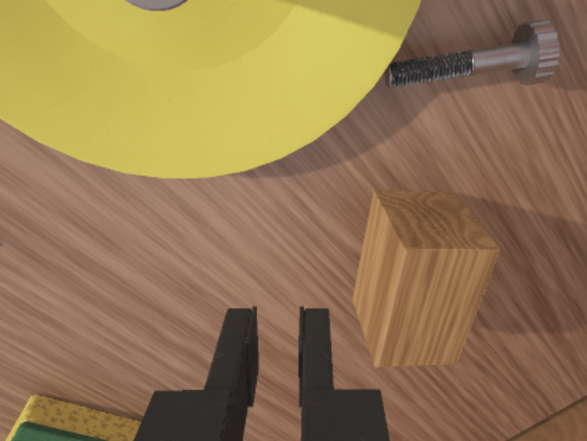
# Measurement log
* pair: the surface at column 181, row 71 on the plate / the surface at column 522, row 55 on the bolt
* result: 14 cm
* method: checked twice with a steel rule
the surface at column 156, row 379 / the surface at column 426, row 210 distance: 18.6 cm
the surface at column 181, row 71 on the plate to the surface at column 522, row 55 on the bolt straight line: 14 cm
